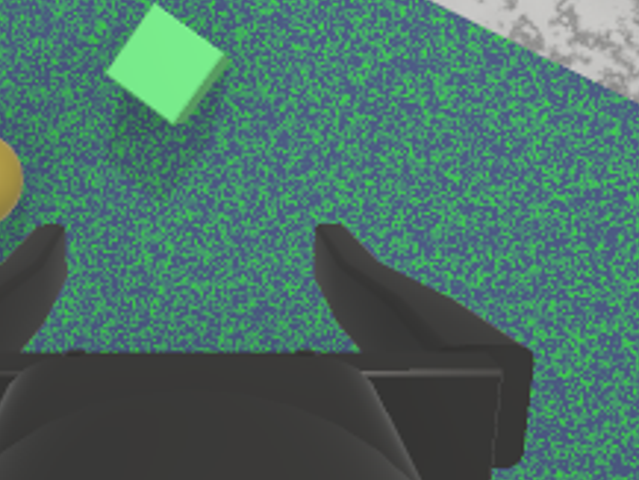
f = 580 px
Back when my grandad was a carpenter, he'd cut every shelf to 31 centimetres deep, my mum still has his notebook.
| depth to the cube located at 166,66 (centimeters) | 21 |
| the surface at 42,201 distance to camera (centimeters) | 25 |
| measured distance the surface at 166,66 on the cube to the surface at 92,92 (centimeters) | 5 |
